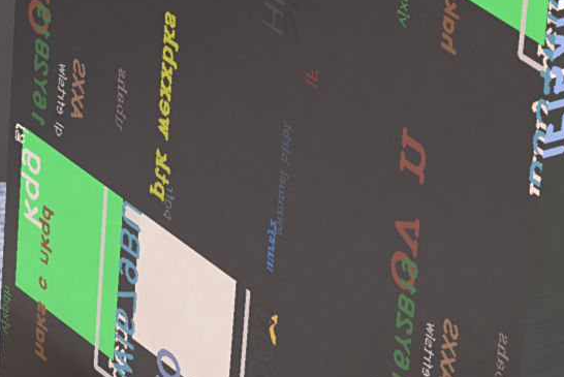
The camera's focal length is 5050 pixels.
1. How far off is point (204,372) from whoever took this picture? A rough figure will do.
112cm
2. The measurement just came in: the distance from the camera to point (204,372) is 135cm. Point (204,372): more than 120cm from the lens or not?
Yes
